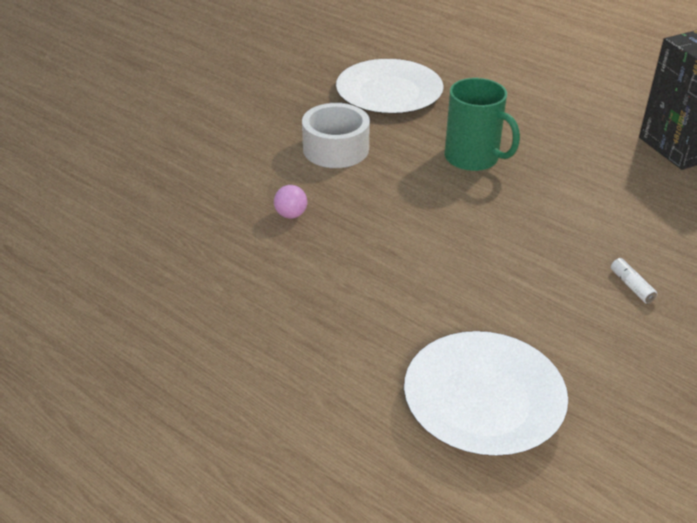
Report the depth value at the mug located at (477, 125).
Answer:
Approximately 120.5 cm
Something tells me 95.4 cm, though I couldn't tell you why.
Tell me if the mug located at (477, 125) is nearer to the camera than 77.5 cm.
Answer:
No
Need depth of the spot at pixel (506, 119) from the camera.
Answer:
Approximately 119.6 cm
